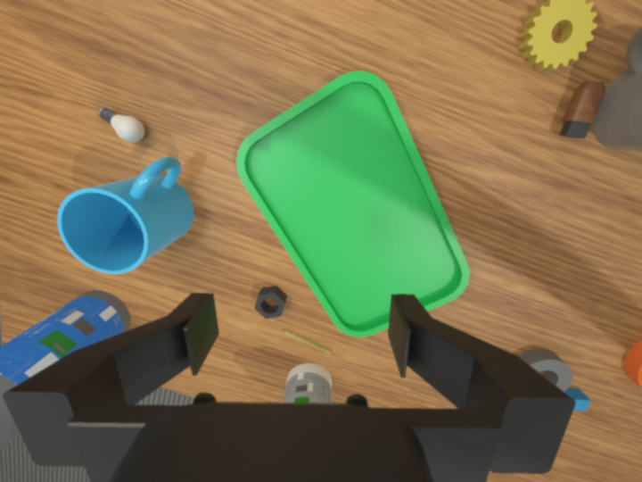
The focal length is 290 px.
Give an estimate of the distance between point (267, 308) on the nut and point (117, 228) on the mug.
Approx. 0.177m.
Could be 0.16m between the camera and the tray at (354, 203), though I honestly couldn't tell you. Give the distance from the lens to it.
Approx. 0.303m.
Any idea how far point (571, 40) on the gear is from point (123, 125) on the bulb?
Approx. 0.388m.
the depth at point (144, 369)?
Approx. 0.098m.
